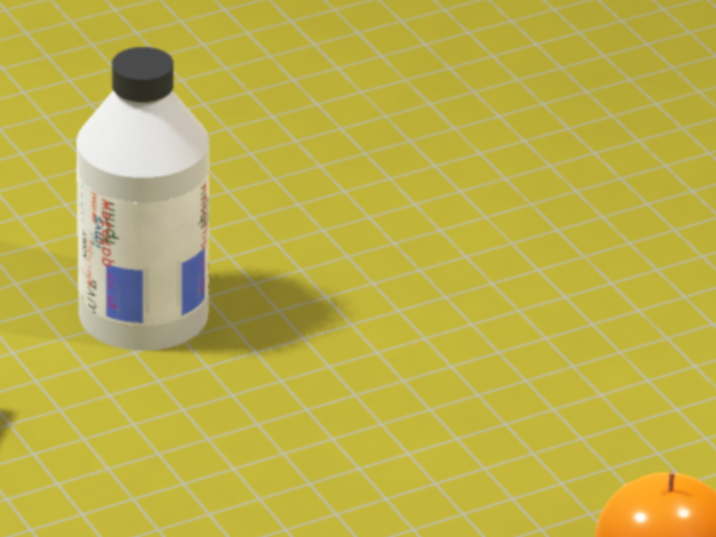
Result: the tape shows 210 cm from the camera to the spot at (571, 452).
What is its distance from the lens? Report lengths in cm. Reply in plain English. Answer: The answer is 210 cm.
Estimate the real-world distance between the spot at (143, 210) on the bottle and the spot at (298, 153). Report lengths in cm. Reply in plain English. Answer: Straight line: 19 cm.
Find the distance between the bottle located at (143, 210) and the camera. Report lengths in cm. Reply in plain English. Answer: That's 211 cm.
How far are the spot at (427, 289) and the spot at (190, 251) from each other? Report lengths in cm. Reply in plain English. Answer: It comes to 12 cm.
